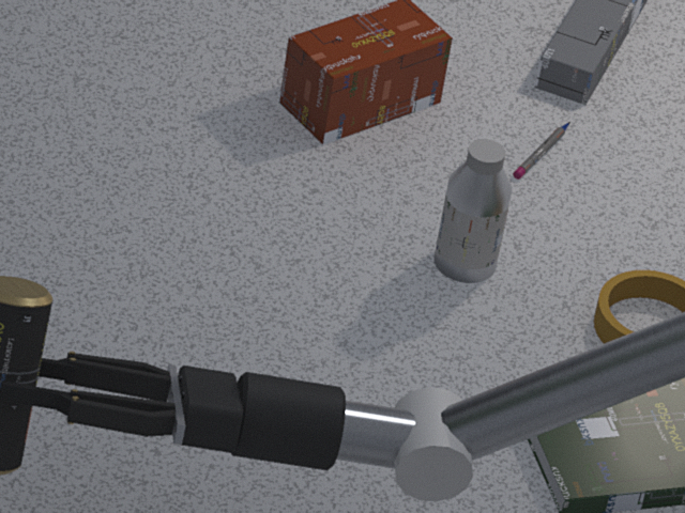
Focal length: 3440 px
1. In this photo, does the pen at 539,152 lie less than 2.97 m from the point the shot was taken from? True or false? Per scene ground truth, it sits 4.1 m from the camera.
False
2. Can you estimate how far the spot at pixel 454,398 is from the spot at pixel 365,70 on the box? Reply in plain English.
0.68 m
